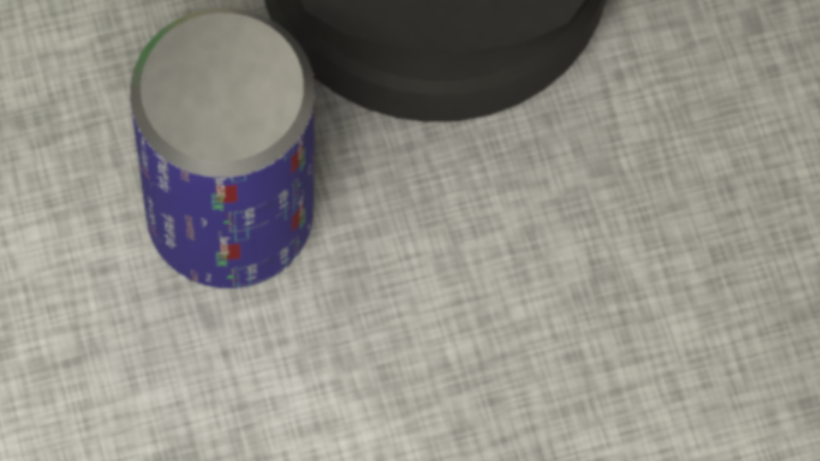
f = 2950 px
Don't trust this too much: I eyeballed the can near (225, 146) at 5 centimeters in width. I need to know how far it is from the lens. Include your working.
Actual size ≈ 6.3 cm
Edge pixels: (137, 149), (313, 149)
Size in pixels = 313 - 137 = 176 px
Depth = focal length × actual size / size in pixels = 2950 × 6.3 / 176 = 105.6 cm
